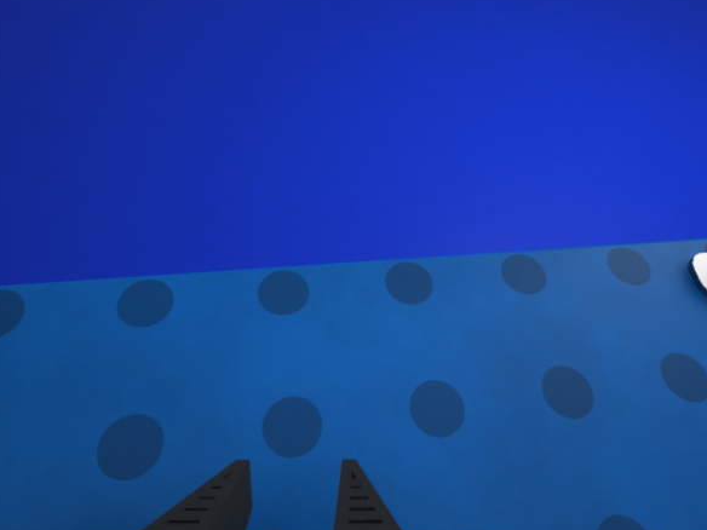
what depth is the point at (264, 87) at 122.1 centimeters.
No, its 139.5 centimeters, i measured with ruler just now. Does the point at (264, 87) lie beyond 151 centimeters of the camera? No.
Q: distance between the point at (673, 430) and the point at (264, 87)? 142.3 centimeters.
